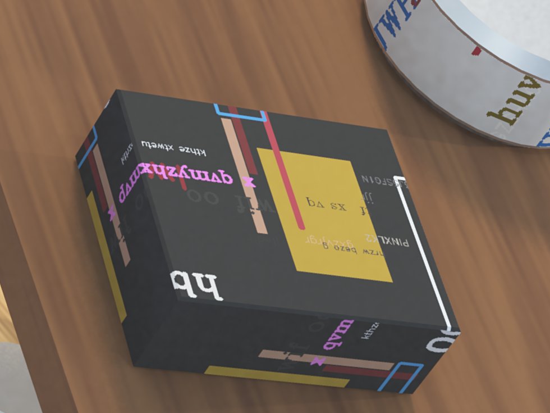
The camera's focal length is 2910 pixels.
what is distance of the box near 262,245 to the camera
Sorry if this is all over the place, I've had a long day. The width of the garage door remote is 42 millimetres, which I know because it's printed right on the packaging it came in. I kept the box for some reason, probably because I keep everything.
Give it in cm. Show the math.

True span ≈ 9.1 cm
Endpoints: (94, 224), (434, 258)
Apparent span = √((434 − 94)² + (258 − 224)²) = 342 px
Distance from the camera = focal length × true span / apparent span = 2910 × 9.1 / 342 = 77.4 cm
